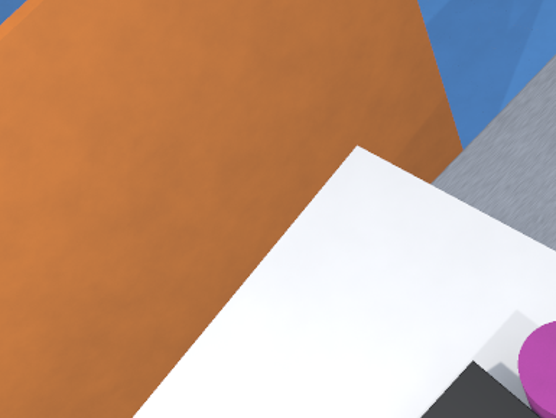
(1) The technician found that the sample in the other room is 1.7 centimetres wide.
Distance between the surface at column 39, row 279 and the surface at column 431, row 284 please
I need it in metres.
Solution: My estimate is 0.489 metres.
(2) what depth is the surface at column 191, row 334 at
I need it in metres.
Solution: Maybe 1.041 metres.
